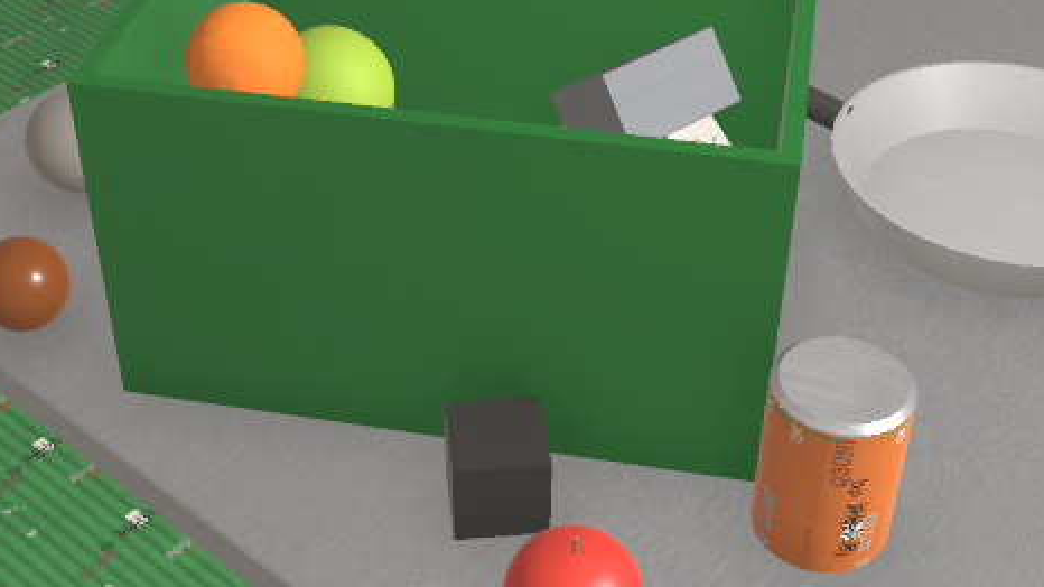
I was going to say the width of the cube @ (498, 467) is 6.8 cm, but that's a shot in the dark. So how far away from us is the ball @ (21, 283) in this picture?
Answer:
around 99.7 cm
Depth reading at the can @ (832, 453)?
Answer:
around 81.8 cm
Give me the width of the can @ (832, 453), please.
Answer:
around 7.2 cm
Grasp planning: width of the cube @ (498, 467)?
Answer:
around 5.5 cm
